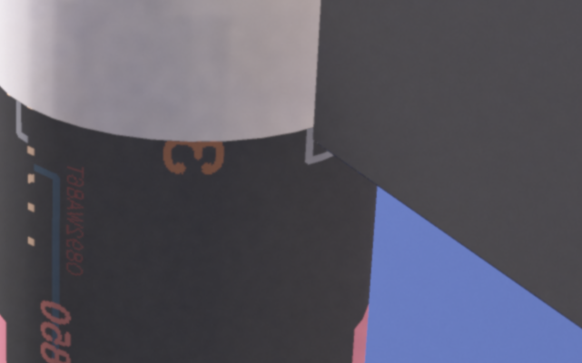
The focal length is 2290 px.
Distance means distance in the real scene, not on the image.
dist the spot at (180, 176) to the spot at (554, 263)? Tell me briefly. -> Around 2.8 in.
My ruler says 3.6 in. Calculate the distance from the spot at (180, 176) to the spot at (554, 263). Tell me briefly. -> According to the information above, 3.6 in.
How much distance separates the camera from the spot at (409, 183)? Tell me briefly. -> 14.3 in from the camera.
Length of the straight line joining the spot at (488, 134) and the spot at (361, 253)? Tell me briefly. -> 3.9 in
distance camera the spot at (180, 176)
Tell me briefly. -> The camera is 15.9 in from the spot at (180, 176).
